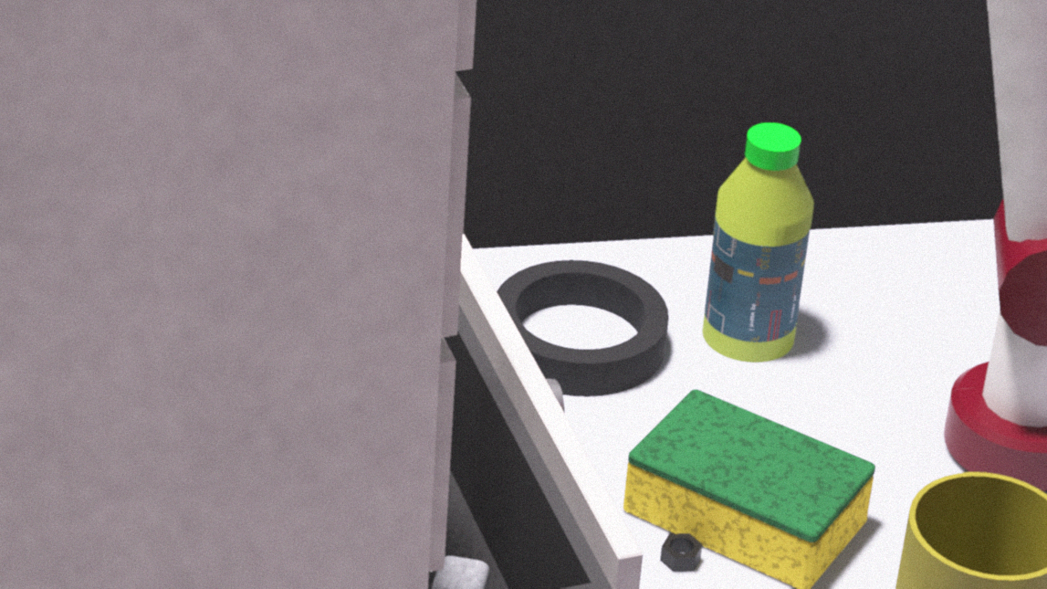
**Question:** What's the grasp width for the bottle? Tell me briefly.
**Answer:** About 0.2ft.

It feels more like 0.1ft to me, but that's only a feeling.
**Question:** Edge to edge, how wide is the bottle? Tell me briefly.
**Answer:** Close to 0.2ft.

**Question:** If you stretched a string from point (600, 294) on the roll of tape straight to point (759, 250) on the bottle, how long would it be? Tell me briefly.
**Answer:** Roughly 0.4ft in a straight line.

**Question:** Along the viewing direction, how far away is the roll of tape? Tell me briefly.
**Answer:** Depth: 5.1ft.

